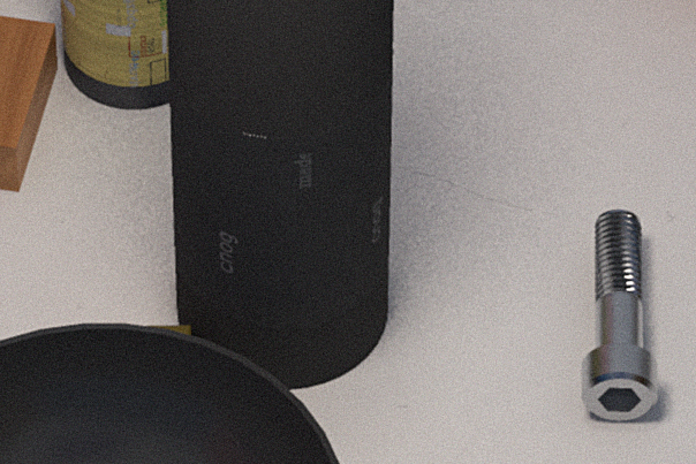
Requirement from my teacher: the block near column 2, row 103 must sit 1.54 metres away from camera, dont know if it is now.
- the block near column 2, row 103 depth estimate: 2.06 metres
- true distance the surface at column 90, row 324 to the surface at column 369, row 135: 0.14 metres
